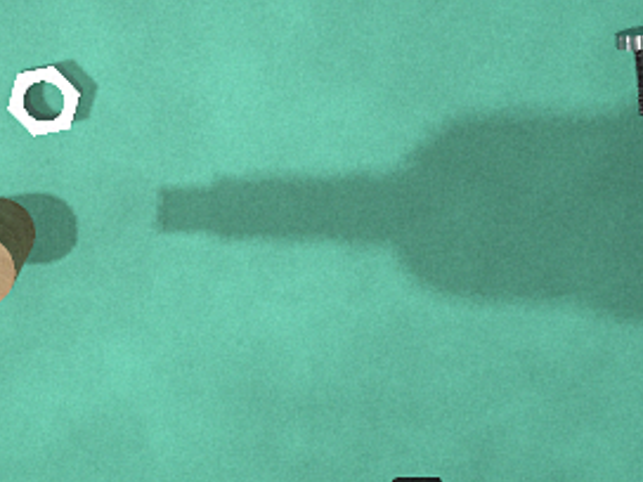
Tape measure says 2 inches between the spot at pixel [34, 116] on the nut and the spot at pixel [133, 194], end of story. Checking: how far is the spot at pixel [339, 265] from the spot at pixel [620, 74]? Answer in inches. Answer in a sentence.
Taking depth into account, the spot at pixel [339, 265] and the spot at pixel [620, 74] are 5.1 inches apart.
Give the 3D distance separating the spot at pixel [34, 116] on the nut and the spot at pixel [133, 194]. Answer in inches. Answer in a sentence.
The spot at pixel [34, 116] on the nut and the spot at pixel [133, 194] are 2 inches apart.
